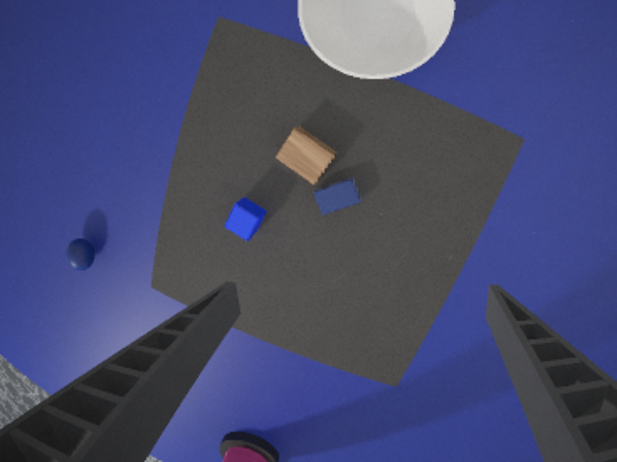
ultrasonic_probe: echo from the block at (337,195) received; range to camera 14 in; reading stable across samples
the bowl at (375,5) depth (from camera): 11.8 in.
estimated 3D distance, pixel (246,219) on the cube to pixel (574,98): 13.5 in.
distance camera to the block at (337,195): 14 in.
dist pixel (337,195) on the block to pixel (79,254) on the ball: 13.3 in.
